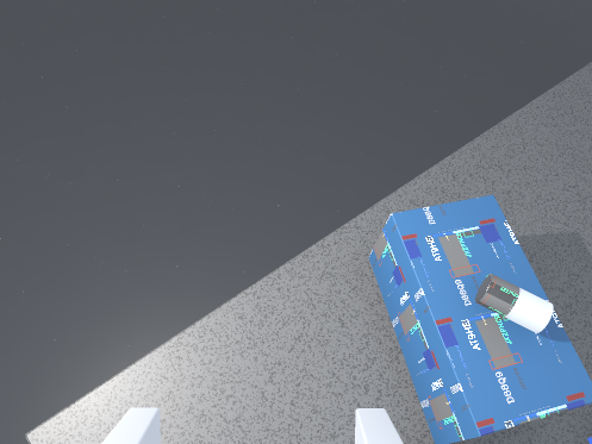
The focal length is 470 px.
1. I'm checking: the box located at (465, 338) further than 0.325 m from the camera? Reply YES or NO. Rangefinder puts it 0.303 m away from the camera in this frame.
NO
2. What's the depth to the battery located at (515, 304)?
0.296 m
